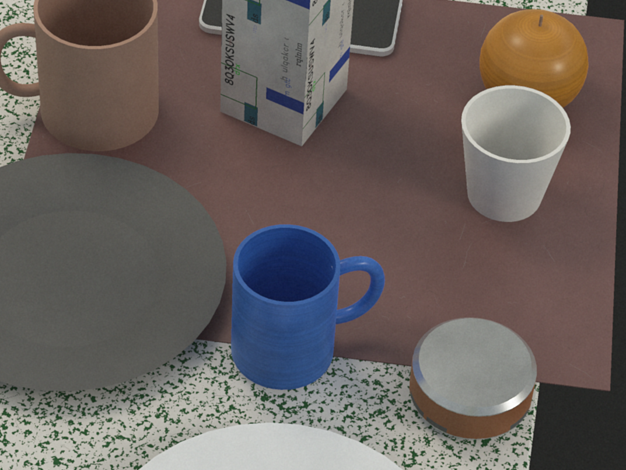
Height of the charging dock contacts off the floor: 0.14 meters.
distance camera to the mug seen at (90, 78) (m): 1.55
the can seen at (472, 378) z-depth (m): 1.43
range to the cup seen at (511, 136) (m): 1.59
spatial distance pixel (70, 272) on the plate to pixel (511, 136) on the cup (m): 0.35
